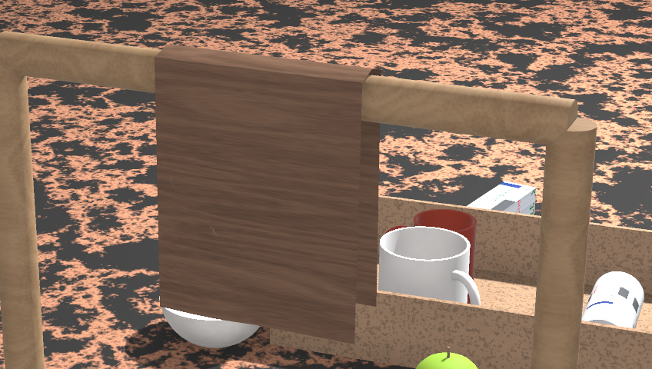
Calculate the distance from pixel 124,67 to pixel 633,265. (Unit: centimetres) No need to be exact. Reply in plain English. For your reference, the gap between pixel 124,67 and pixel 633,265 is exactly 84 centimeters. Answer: The answer is 84 centimeters.
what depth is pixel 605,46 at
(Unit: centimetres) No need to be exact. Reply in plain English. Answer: The depth is 259 centimeters.
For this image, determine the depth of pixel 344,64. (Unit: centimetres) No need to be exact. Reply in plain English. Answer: Depth: 246 centimeters.
